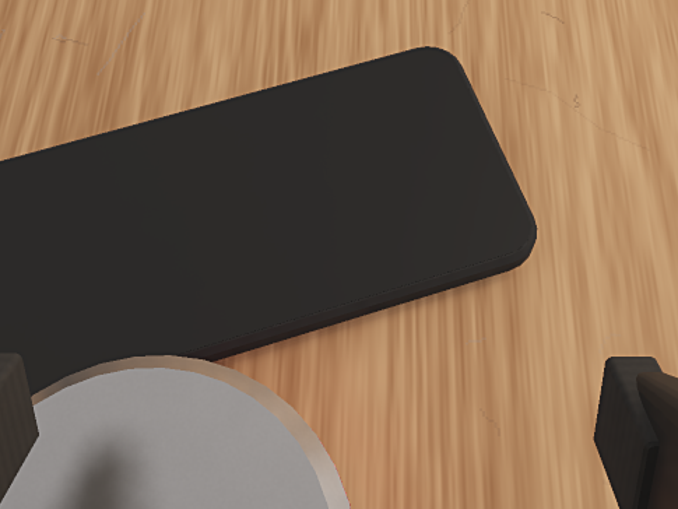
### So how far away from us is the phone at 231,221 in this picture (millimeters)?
212mm

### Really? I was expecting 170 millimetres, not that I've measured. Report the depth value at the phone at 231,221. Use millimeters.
212mm

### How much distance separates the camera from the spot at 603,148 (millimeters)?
226mm

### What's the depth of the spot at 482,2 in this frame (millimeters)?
251mm

